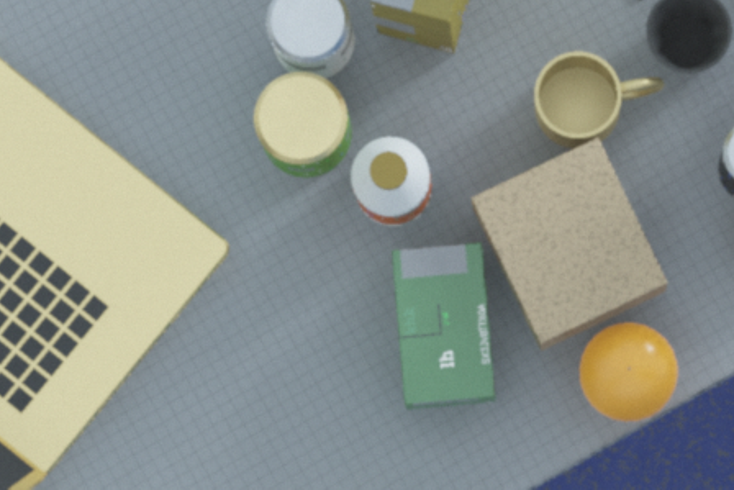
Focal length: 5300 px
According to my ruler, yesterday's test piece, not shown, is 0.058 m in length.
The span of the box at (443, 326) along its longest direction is 0.13 m.
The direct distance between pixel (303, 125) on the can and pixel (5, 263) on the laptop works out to 0.28 m.
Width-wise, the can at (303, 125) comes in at 0.07 m.
